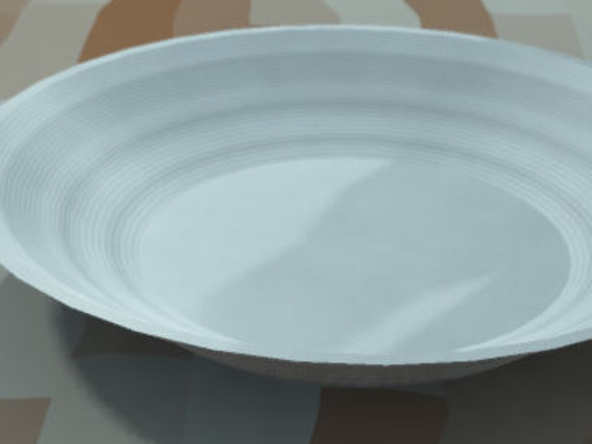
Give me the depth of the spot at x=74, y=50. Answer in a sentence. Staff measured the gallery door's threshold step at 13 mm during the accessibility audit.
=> The camera sees the spot at x=74, y=50 at a depth of 432 mm.
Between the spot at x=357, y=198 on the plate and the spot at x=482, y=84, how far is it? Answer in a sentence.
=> The direct distance between the spot at x=357, y=198 on the plate and the spot at x=482, y=84 works out to 48 mm.
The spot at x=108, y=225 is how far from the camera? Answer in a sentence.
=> The camera is separated from the spot at x=108, y=225 by 320 mm.
